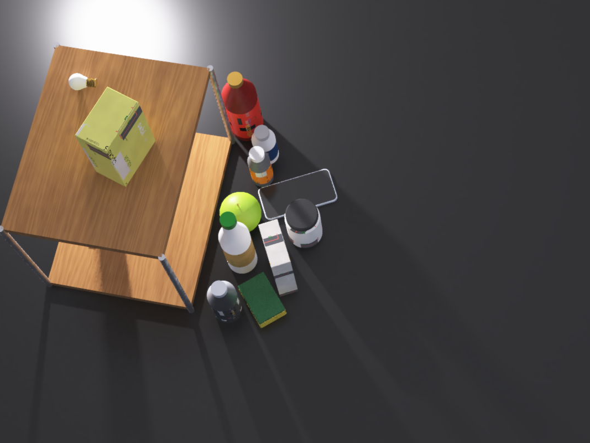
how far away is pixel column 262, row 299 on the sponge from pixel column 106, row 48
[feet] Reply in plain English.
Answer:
2.2 feet
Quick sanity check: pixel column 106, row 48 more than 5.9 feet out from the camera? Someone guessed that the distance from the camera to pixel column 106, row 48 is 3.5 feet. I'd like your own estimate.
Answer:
yes
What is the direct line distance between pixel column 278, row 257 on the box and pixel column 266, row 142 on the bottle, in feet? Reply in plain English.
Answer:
The distance is about 1 foot.
